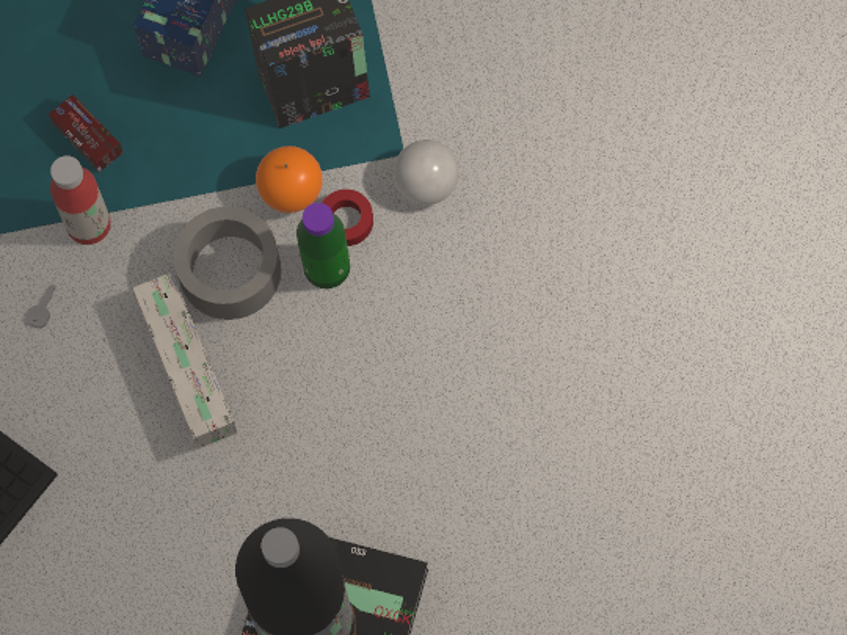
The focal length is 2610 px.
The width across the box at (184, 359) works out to 4 centimetres.
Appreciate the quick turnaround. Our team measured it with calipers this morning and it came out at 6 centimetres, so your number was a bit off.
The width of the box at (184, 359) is 6 centimetres.
